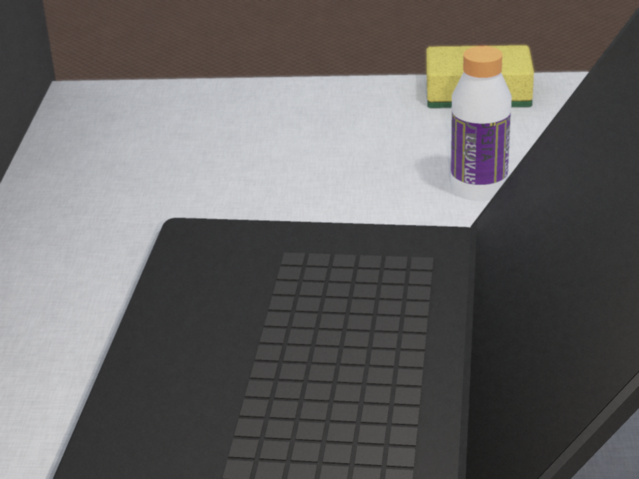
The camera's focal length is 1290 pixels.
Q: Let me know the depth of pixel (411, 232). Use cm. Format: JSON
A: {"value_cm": 97.9}
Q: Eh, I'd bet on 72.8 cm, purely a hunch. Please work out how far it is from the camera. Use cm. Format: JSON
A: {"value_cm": 97.9}
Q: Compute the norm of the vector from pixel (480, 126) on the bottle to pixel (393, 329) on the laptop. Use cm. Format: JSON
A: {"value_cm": 21}
